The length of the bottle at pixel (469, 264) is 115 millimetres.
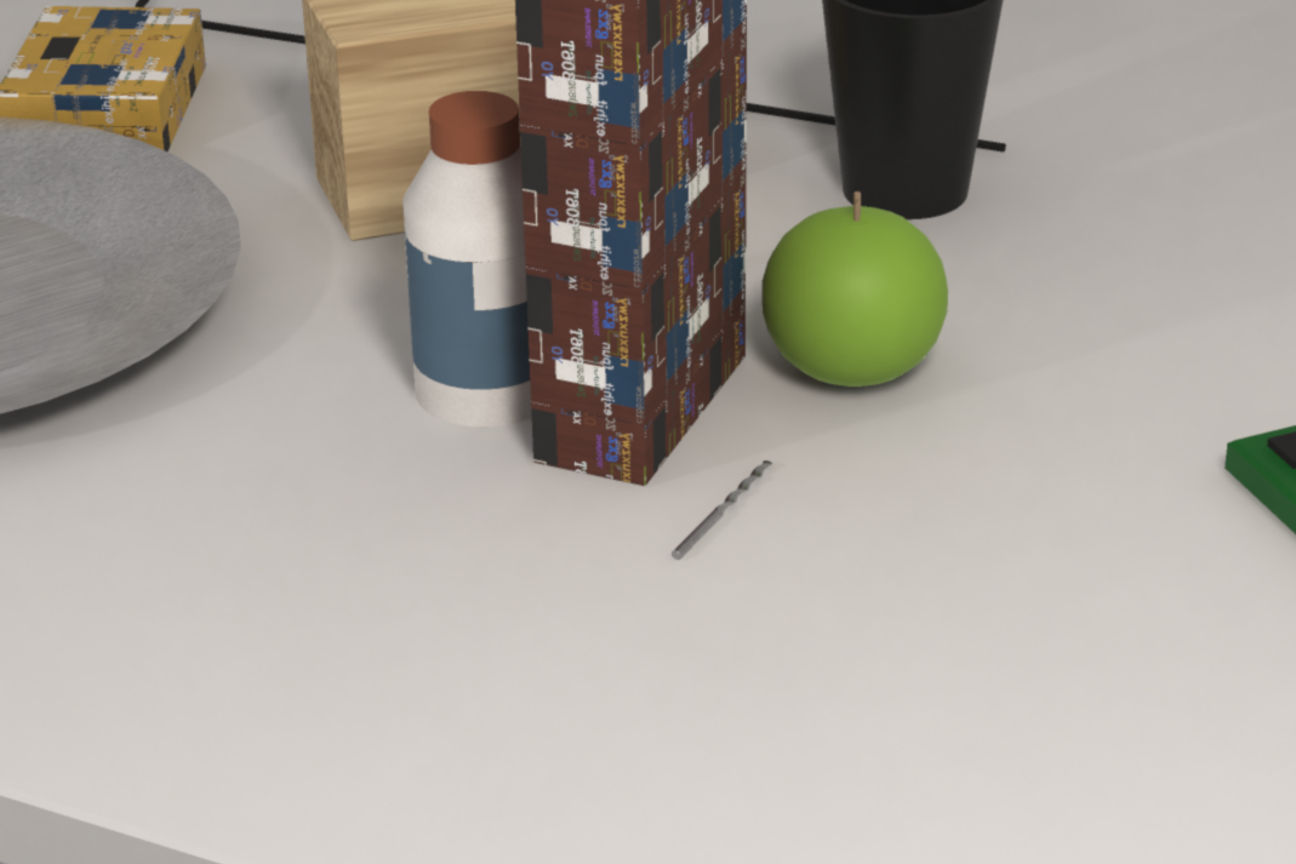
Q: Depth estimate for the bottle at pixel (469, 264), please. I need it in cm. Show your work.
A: Real size ≈ 11.5 cm (your figure)
Edge pixels: (458, 92), (472, 425)
Apparent size = √((472 − 458)² + (425 − 92)²) = 333 px
Focal length ≈ 2970 px
Depth = focal length × real size / apparent size = 2970 × 11.5 / 333 = 102.6 cm
